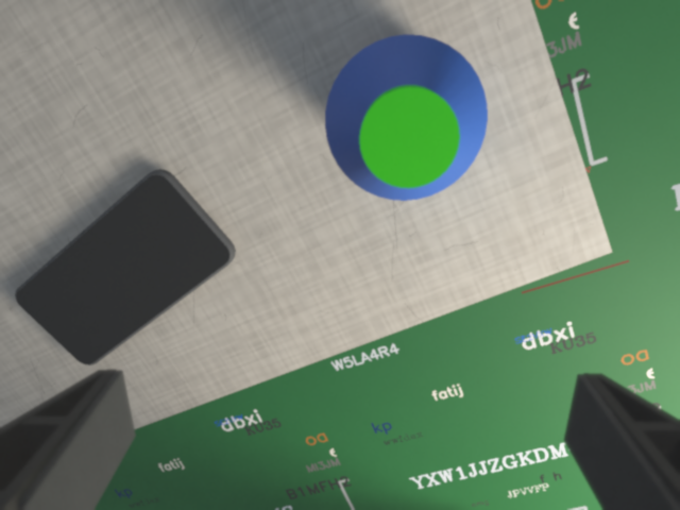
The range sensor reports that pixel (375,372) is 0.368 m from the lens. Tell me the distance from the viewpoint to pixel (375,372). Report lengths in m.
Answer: 0.368 m
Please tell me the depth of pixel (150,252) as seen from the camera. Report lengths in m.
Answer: 0.337 m
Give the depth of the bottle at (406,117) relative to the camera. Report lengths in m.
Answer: 0.158 m
